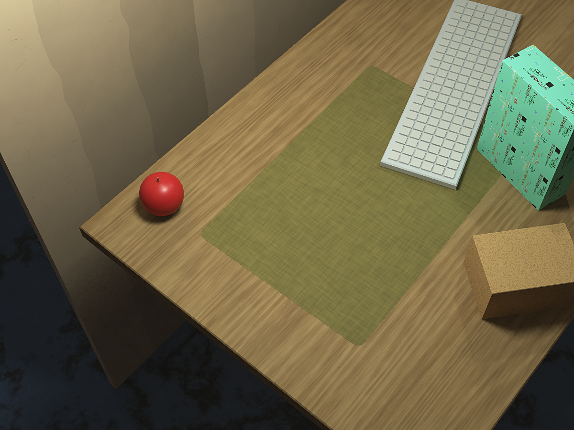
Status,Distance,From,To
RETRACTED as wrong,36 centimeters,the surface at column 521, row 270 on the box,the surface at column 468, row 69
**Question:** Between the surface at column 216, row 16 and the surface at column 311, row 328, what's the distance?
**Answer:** 66.1 centimeters or so.

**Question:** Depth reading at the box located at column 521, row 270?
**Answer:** 114.2 centimeters, roughly.

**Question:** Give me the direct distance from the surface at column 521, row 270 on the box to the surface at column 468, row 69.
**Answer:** My estimate is 45.4 centimeters.

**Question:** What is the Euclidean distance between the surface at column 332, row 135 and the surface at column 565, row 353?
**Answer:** It comes to 109.7 centimeters.

